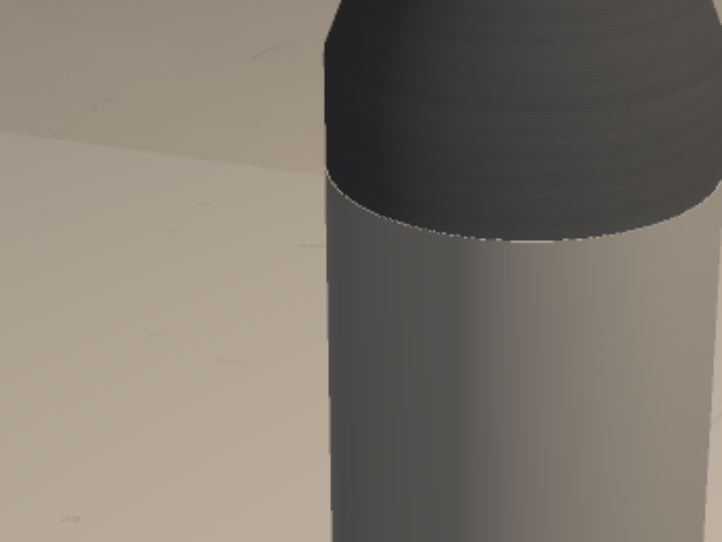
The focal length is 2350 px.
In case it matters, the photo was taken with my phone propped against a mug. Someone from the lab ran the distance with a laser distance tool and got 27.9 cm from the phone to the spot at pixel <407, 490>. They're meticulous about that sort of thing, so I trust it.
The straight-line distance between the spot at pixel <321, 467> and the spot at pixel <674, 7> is 14.6 cm.
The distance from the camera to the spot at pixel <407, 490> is 27.9 cm.
